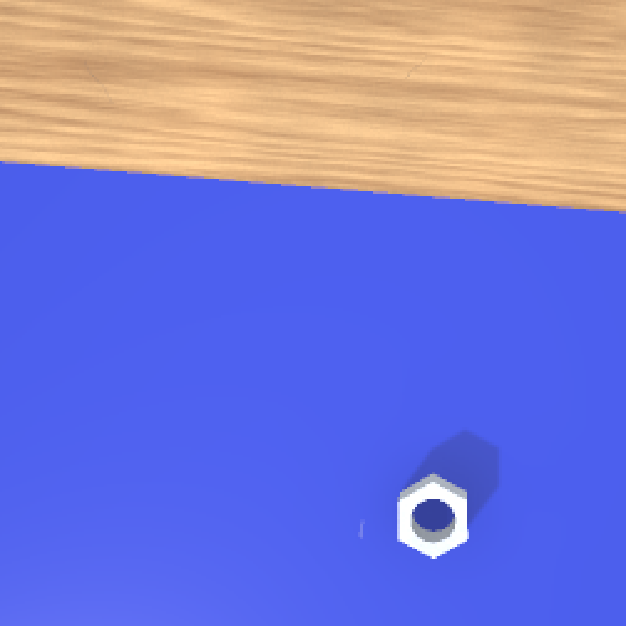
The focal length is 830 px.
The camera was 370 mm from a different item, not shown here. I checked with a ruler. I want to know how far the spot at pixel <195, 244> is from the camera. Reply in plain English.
The camera is separated from the spot at pixel <195, 244> by 243 mm.

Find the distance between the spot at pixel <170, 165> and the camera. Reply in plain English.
Measured from the camera, the spot at pixel <170, 165> is 244 mm away.

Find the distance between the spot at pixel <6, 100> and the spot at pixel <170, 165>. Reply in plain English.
The distance from the spot at pixel <6, 100> to the spot at pixel <170, 165> is 49 mm.

